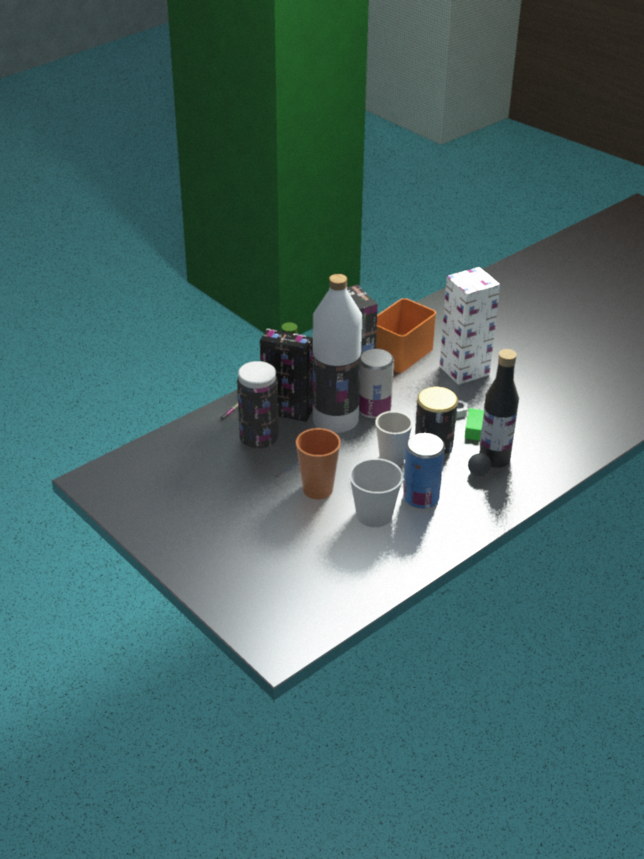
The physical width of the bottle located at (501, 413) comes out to 0.06 m.
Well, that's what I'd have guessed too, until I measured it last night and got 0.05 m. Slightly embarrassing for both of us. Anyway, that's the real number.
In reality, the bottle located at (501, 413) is 0.05 m wide.
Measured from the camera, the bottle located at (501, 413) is 1.8 m away.
